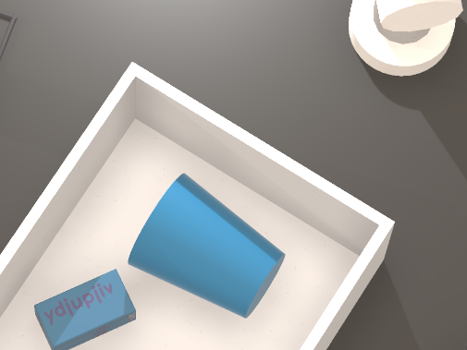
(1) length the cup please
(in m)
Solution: About 0.12 m.
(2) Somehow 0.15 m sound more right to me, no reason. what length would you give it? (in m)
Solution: About 0.12 m.
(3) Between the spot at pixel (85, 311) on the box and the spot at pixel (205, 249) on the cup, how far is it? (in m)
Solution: About 0.12 m.
